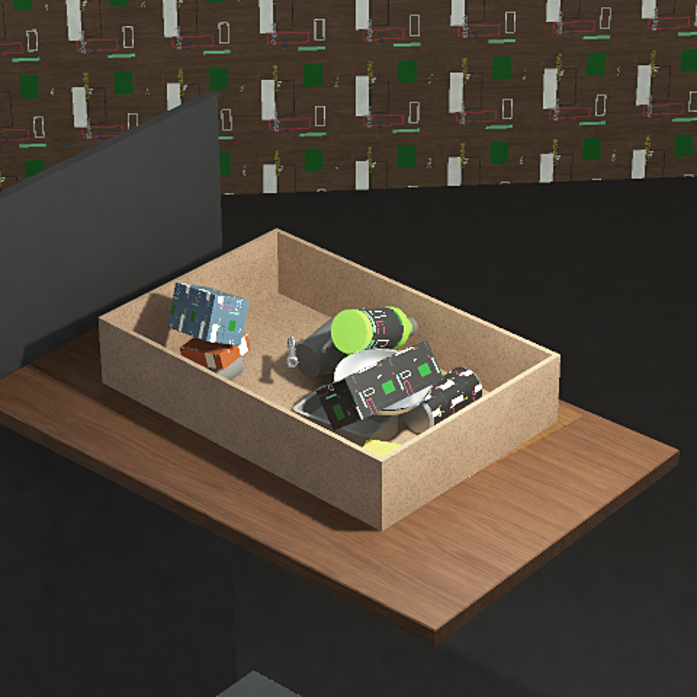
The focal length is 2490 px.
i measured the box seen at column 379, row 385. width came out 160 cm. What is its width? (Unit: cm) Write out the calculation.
160 cm can't be right, so I'll go by the picture.
Depth: about 363.5 cm
Edges: (370, 365), (389, 405)
Size in pixels = sqrt((389 - 370)^2 + (405 - 365)^2) = 44 px
Real size = depth * size in pixels / focal length = 363.5 * 44 / 2490 = 6.4 cm
